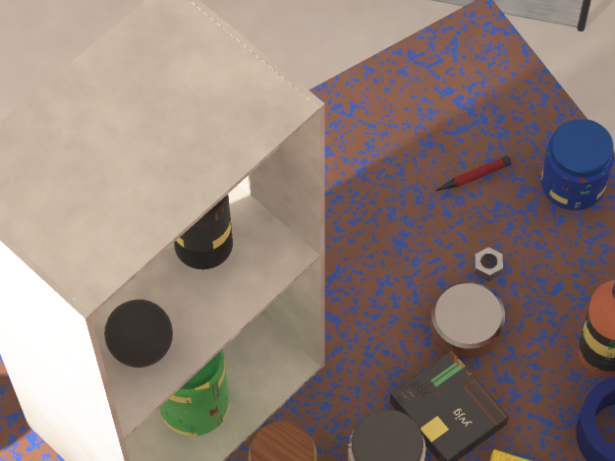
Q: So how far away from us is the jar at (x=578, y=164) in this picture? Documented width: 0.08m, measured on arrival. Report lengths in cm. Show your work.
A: Actual size = 8.0 cm, as given
Opposite edges: (546, 155), (609, 173)
Size in the image = sqrt((609 - 546)^2 + (173 - 155)^2) = 66 px
Focal length: about 1870 px
Depth = focal length * actual size / size in the image = 1870 * 8.0 / 66 = 226.7 cm
